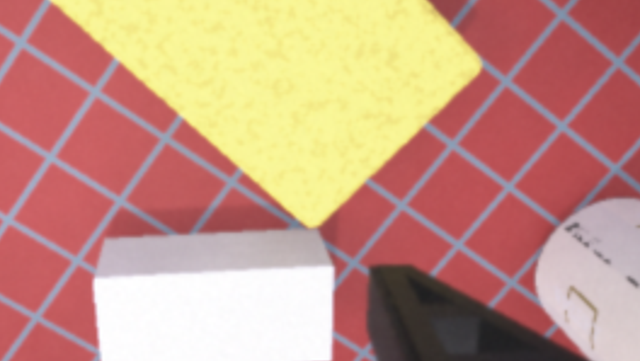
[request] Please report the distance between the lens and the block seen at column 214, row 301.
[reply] 21.3cm
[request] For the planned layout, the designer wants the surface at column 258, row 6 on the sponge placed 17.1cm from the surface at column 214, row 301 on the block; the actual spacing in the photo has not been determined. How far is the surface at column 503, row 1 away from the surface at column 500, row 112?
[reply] 3.6cm
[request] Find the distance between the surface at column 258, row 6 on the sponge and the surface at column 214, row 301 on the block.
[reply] 8.9cm
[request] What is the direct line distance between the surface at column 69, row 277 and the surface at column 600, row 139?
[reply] 18.7cm
